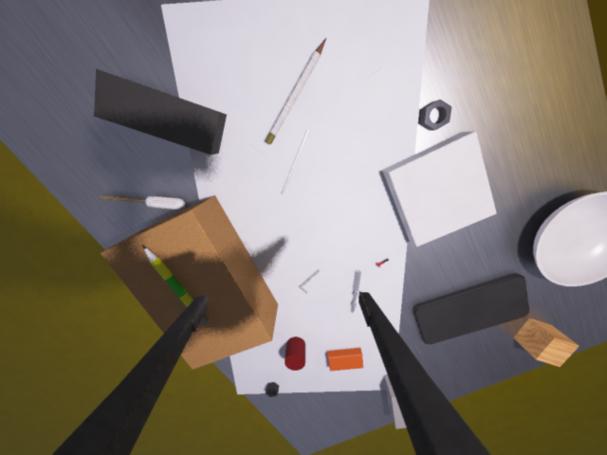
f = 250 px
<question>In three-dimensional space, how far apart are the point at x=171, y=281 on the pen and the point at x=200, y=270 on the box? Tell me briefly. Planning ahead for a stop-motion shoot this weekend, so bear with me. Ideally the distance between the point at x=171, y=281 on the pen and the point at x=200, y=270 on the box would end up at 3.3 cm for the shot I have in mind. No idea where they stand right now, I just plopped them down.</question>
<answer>About 2.9 cm, straight-line.</answer>
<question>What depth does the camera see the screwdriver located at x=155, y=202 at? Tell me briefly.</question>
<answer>Looks like 28.9 cm.</answer>
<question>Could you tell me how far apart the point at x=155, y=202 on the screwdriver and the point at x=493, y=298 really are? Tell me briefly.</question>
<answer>Approximately 44.6 cm.</answer>
